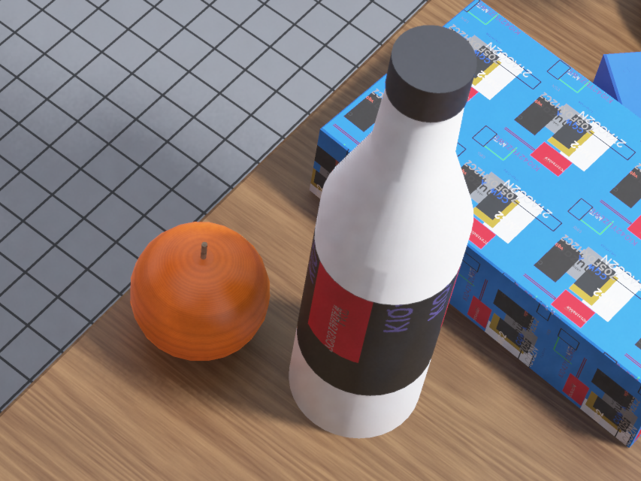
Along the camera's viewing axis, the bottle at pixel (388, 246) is 69 centimetres out.
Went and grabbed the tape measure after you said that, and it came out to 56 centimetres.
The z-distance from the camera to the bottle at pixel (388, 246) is 56 centimetres.
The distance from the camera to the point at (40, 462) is 64 centimetres.
